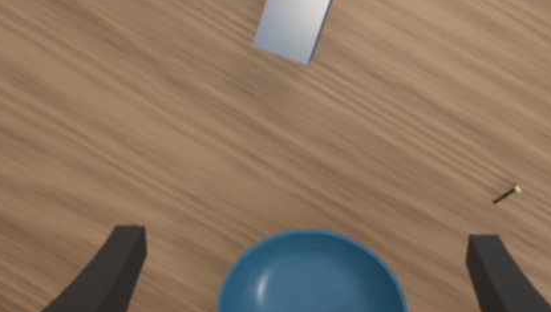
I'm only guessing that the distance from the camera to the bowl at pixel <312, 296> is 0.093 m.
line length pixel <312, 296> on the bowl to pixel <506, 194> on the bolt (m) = 0.166
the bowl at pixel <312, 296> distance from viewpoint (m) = 0.49
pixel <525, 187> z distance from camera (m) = 0.45
